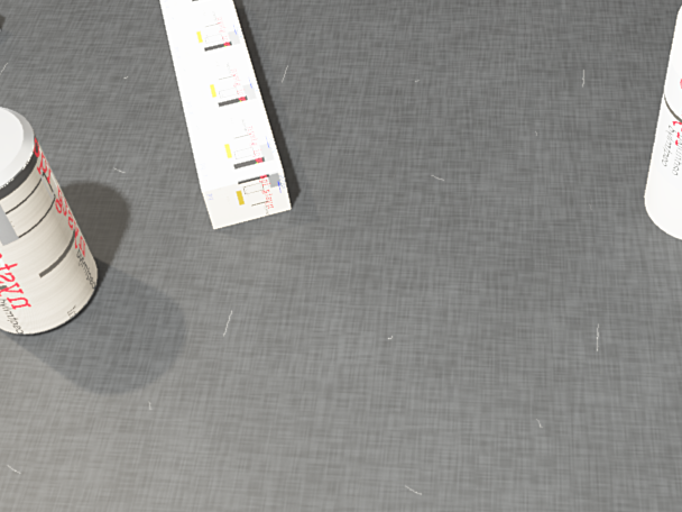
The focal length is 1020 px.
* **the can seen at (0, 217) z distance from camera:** 0.513 m.
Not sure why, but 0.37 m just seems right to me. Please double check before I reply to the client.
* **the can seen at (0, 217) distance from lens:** 0.513 m.
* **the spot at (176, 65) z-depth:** 0.666 m.
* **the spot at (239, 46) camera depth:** 0.672 m.
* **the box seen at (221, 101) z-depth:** 0.641 m.
